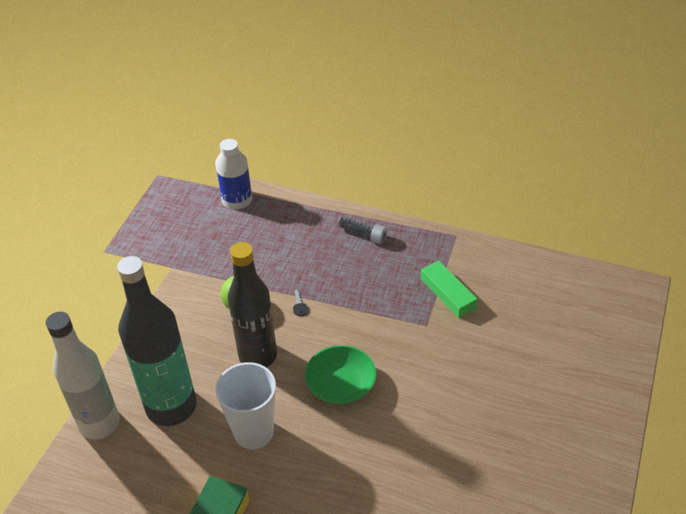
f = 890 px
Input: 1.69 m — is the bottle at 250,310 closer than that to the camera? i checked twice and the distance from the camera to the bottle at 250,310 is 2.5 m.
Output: No
